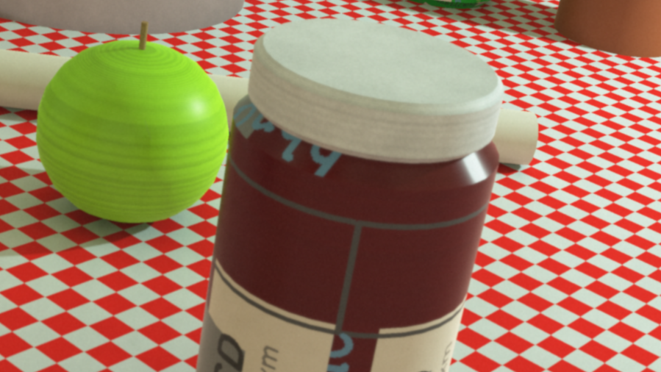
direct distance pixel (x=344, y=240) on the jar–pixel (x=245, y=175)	30 mm.
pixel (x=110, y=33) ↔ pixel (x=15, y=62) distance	130 mm.
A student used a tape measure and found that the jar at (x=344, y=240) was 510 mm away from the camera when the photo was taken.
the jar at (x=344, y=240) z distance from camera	510 mm.
